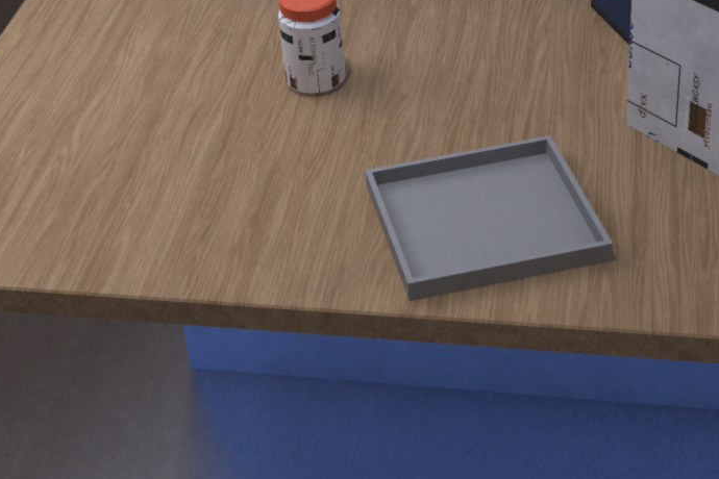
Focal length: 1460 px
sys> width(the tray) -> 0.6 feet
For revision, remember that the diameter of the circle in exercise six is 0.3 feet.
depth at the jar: 4.8 feet
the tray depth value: 4.3 feet
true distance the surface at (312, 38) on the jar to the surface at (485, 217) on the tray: 0.9 feet
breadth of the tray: 0.6 feet
